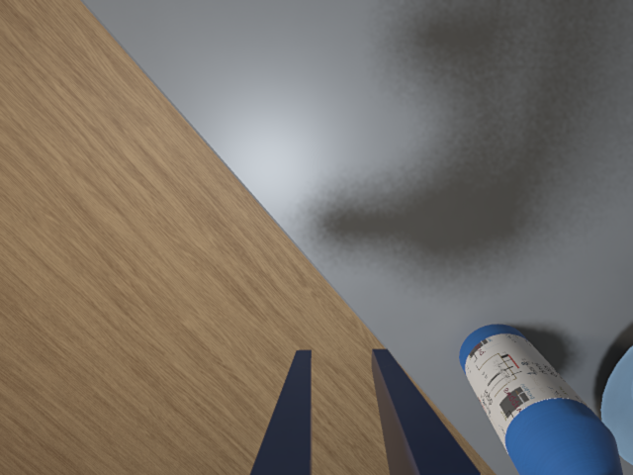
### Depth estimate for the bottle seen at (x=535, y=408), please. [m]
0.216

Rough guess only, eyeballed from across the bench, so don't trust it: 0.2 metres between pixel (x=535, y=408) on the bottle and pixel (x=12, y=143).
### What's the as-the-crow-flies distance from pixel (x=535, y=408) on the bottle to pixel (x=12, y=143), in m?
1.508

